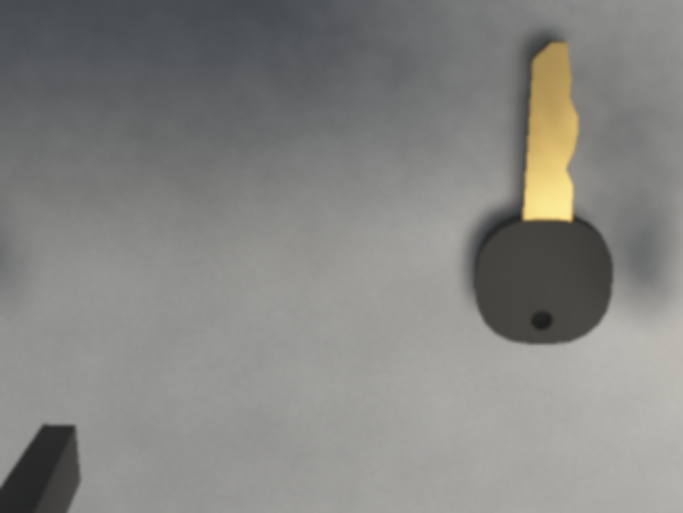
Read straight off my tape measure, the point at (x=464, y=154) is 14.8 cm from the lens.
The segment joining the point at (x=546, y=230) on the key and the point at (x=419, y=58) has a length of 3 cm.
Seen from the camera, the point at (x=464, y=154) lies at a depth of 14.8 cm.
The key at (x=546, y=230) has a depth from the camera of 14.9 cm.
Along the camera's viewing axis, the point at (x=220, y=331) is 16 cm out.
